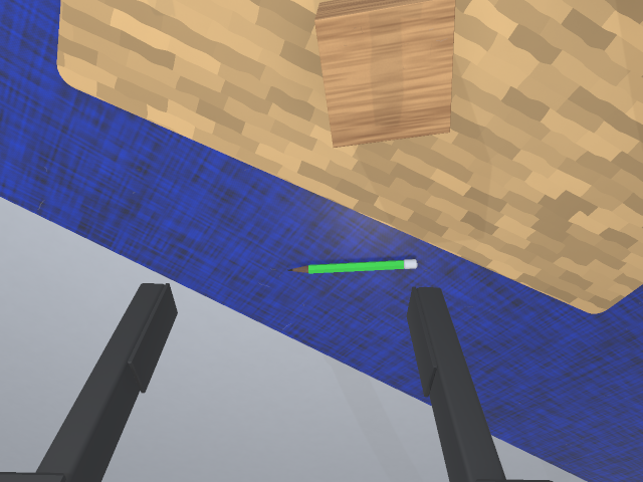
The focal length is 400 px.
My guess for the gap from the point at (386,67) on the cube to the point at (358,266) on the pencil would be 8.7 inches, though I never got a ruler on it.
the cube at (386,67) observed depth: 7.4 inches.
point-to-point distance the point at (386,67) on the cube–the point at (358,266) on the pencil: 7.3 inches.
